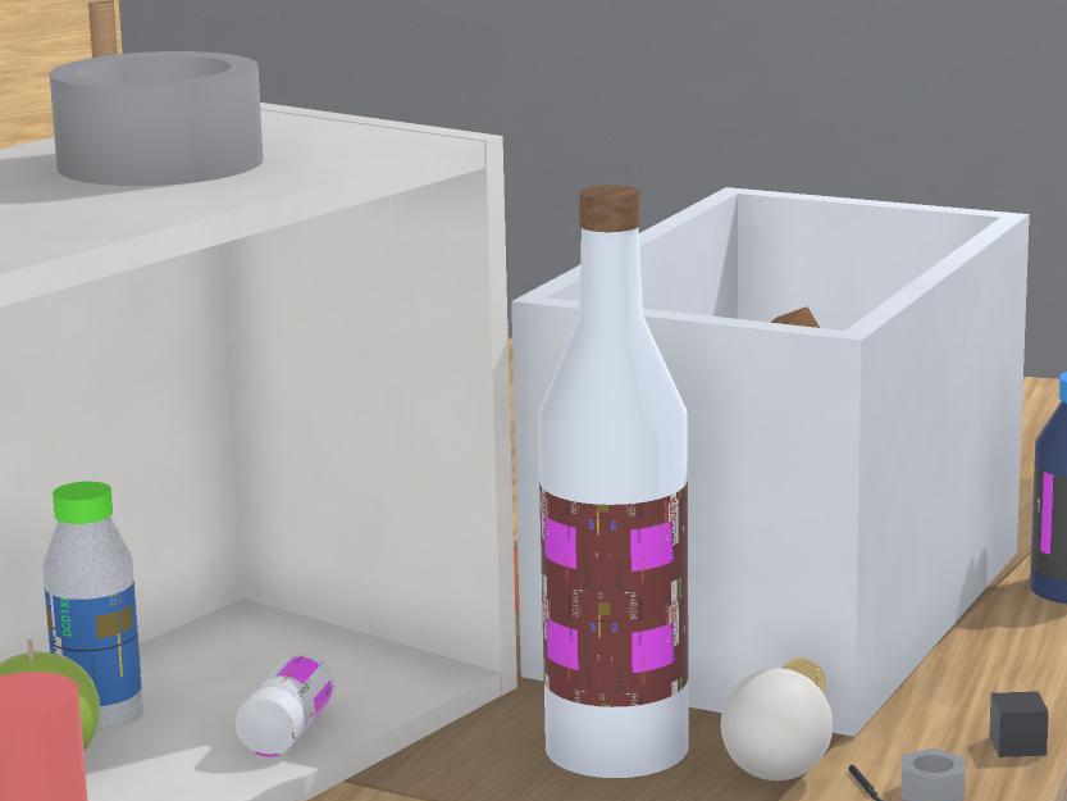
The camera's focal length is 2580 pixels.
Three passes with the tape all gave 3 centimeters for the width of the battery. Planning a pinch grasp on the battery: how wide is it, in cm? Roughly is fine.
3 centimeters
